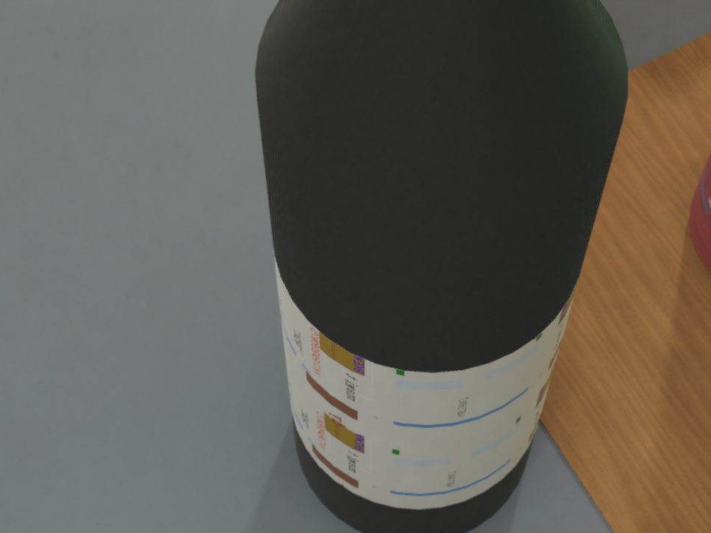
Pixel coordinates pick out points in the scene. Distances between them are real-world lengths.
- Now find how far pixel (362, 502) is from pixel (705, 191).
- It's about 17.8 cm.
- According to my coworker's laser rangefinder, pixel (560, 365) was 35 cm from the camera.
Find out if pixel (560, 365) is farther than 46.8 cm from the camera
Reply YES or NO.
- NO
